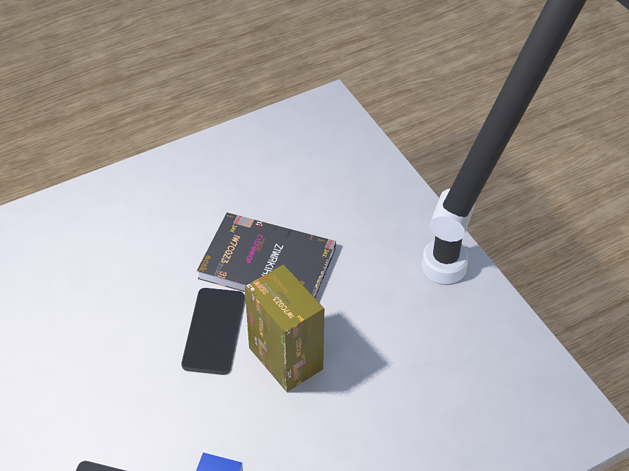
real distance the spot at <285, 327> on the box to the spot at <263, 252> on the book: 0.27m
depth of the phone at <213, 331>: 1.63m
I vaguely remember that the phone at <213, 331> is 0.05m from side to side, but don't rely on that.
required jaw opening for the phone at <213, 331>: 0.07m
